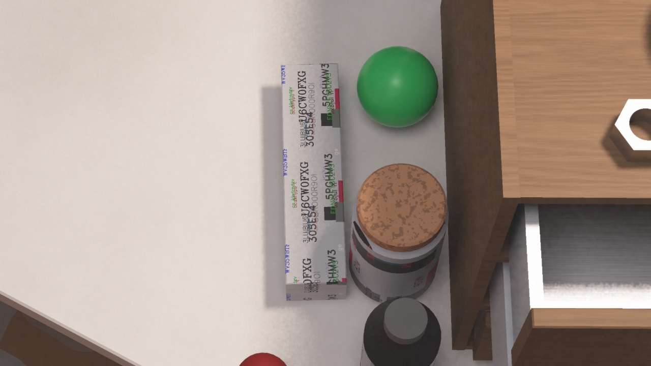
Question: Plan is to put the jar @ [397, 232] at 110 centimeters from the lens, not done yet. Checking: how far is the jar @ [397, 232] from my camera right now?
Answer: Roughly 97 centimeters from the viewpoint.

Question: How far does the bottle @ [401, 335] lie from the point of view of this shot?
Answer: Maybe 94 centimeters.

